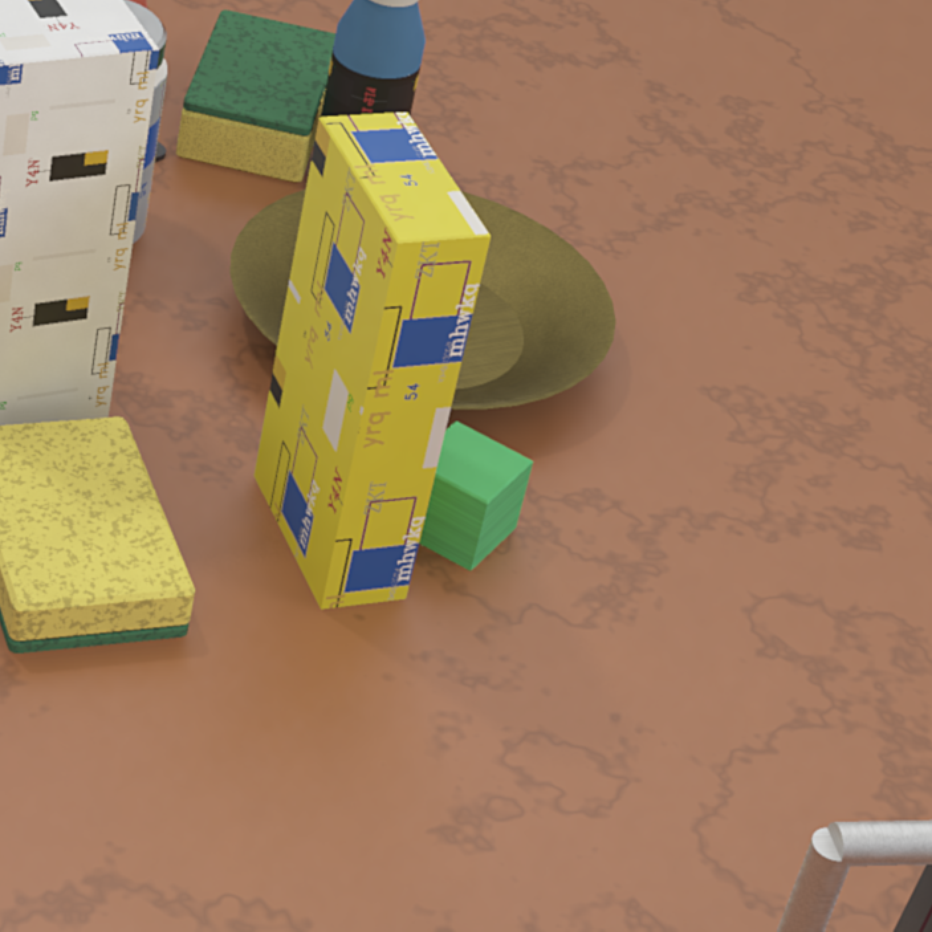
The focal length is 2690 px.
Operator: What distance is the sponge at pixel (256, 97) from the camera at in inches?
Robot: Estimated at 53 inches.
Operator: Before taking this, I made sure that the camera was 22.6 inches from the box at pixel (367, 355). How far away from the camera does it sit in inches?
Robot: The answer is 22.6 inches.
